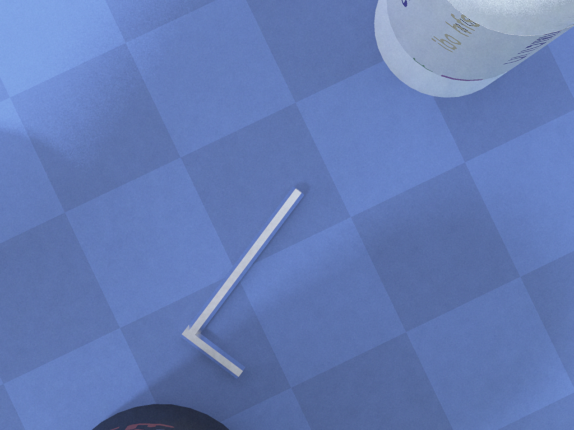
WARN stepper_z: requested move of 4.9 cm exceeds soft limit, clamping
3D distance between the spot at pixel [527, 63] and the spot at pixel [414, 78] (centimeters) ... 5.3
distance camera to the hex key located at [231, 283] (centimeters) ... 36.1
